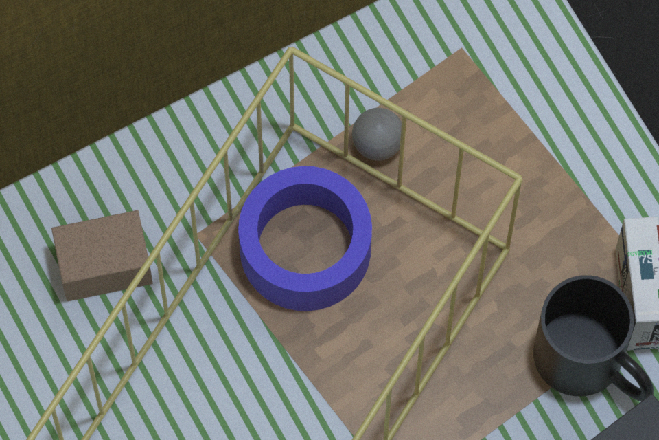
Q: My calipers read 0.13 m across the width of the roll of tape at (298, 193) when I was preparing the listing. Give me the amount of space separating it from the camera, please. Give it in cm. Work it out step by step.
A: Real size ≈ 13.0 cm (from the question)
Edges: (239, 238), (371, 238)
Size in the image = 371 − 239 = 132 px
Focal length ≈ 2960 px
Depth = focal length × real size ÷ size in the image = 2960 × 13.0 ÷ 132 = 291.5 cm
